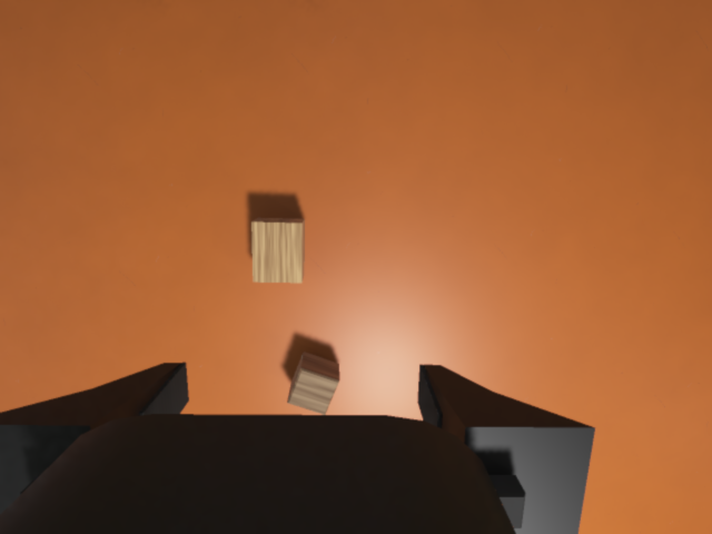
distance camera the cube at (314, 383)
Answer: 13.4 inches.
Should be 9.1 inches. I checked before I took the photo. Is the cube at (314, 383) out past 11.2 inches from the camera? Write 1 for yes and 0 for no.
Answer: 0
